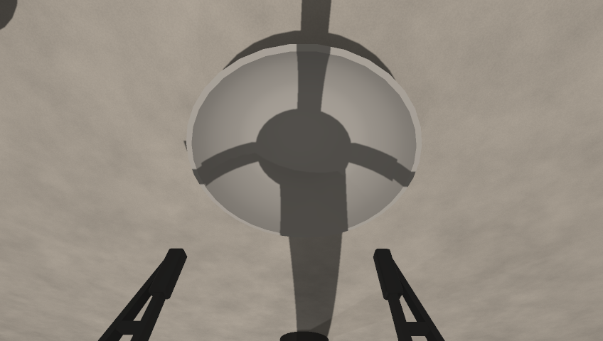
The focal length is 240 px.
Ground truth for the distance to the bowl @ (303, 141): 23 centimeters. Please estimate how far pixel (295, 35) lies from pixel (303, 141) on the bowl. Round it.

9 centimeters

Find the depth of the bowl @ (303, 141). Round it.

23 centimeters

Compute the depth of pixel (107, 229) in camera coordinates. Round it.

33 centimeters

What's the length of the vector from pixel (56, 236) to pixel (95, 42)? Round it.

31 centimeters

